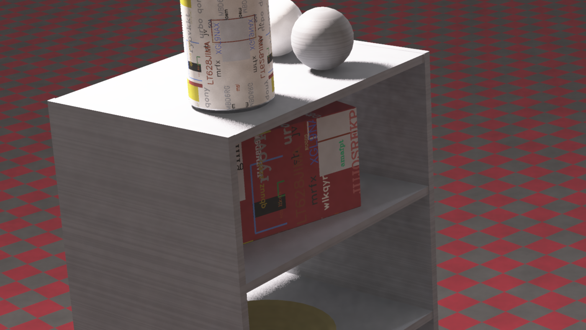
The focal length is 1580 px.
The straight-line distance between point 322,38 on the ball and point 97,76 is 6.8 feet.
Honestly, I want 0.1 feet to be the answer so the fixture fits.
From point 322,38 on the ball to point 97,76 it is 6.8 feet.
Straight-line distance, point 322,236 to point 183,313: 0.5 feet.
